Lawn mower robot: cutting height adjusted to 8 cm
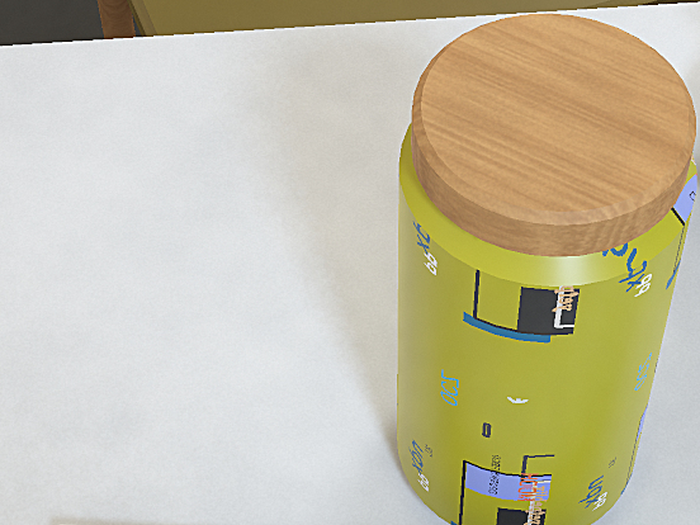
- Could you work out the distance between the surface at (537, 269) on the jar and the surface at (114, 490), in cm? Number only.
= 16.9
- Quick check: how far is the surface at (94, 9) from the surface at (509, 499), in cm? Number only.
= 141.6
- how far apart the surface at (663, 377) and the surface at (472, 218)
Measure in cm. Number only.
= 15.9
